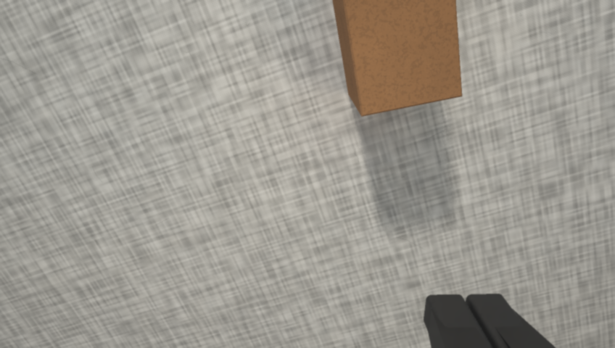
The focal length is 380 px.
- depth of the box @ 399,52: 16.3 centimeters
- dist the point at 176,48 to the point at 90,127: 8.2 centimeters
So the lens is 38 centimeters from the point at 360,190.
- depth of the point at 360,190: 38 centimeters
